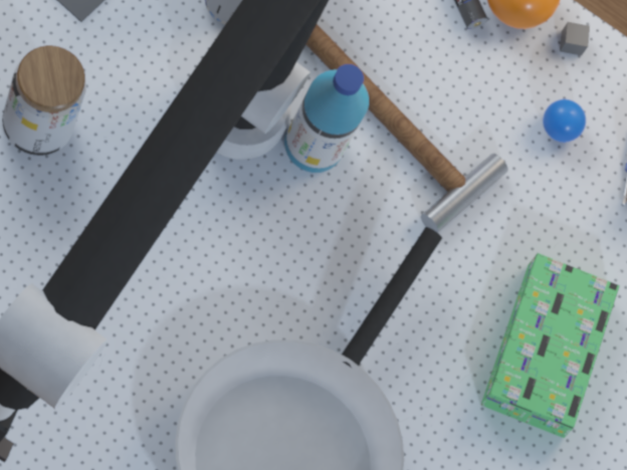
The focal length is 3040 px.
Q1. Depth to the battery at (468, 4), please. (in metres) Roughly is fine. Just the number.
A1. 3.4

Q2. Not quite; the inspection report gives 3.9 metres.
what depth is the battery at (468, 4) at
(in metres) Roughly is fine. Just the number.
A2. 3.9

